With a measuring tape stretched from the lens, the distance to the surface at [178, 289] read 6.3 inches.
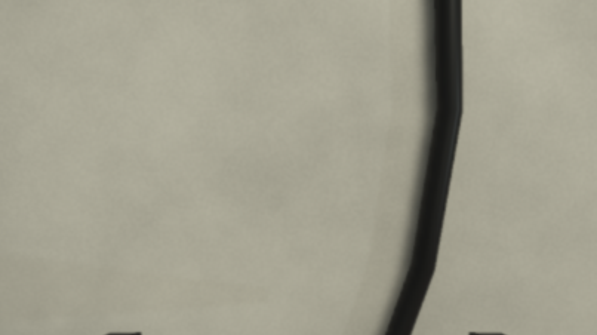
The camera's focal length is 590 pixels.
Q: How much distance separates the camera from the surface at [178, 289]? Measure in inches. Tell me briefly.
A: According to the information above, 6.3 inches.
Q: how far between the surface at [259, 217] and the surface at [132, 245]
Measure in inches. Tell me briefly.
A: I get 1.4 inches.
